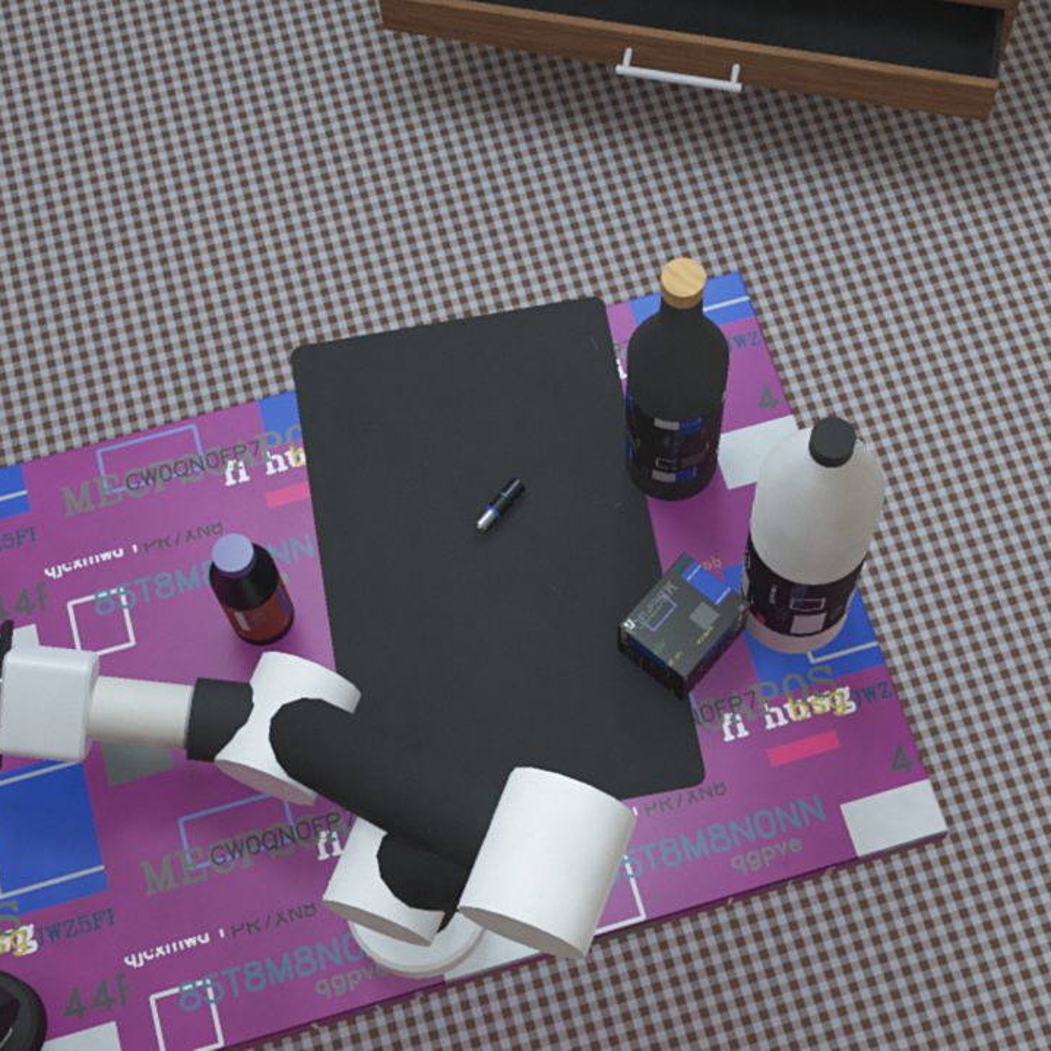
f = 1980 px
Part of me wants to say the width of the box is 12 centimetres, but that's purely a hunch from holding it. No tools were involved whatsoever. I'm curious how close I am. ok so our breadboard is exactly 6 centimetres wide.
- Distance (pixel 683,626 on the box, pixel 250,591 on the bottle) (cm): 33
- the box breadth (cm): 9
